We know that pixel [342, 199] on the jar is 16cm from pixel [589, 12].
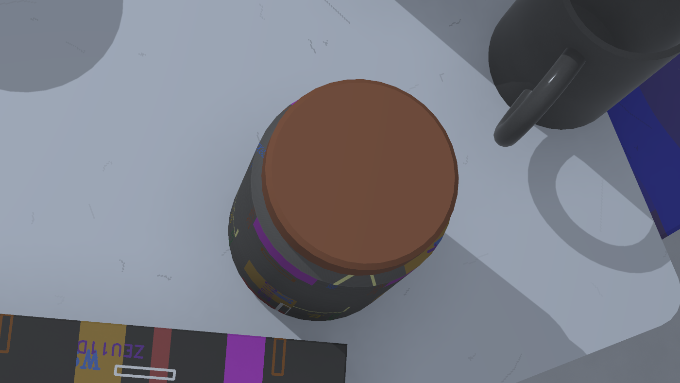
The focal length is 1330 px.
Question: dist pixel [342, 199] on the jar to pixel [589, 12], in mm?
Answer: 160mm

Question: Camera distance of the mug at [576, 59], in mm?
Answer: 397mm

